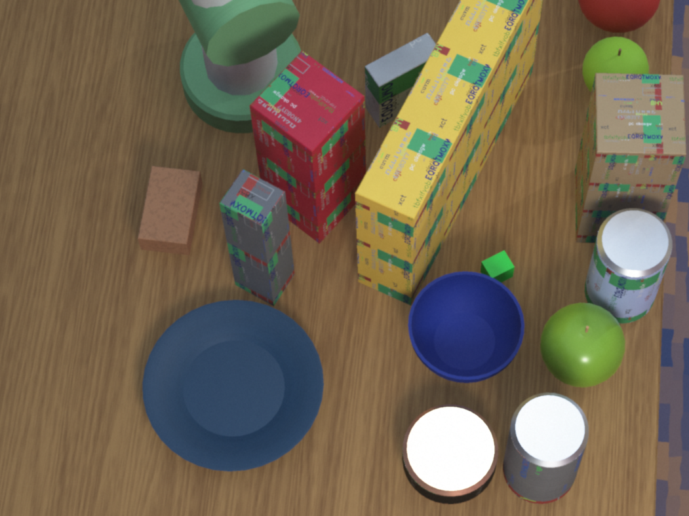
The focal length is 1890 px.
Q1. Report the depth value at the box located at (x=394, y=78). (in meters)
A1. about 1.8 meters

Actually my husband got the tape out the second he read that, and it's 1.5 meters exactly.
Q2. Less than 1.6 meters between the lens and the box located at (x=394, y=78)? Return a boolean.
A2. true

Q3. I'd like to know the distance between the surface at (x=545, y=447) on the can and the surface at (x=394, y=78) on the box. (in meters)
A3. about 0.3 meters

